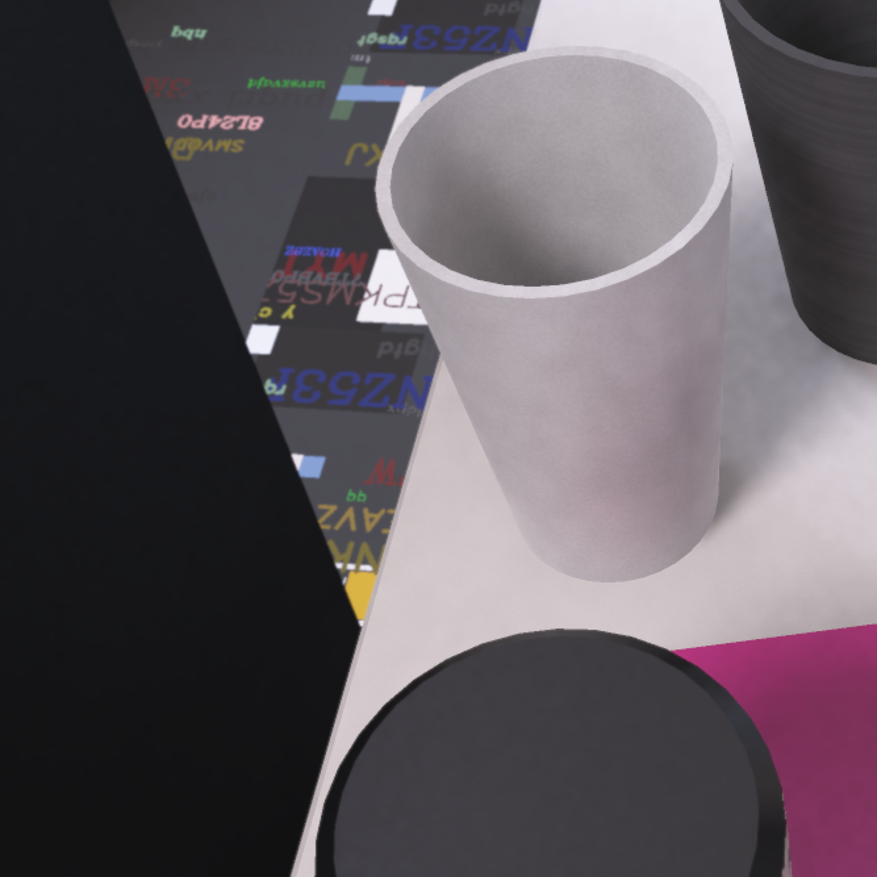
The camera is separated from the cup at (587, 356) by 37.3 centimetres.
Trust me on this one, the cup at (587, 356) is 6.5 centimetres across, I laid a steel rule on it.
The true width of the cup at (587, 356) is 6.5 centimetres.
